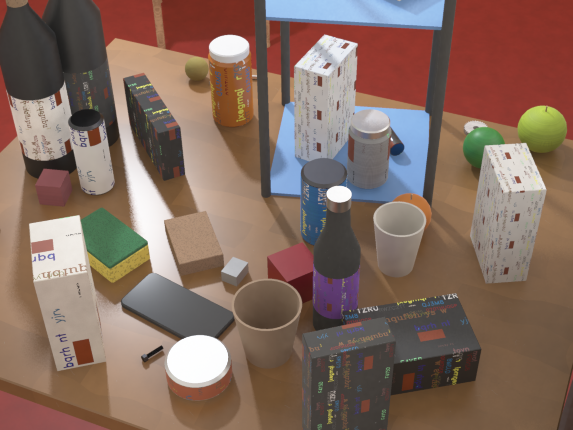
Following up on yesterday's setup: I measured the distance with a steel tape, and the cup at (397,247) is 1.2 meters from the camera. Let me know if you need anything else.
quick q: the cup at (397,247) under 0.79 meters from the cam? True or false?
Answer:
false
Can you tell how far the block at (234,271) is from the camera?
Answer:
approx. 1.23 meters
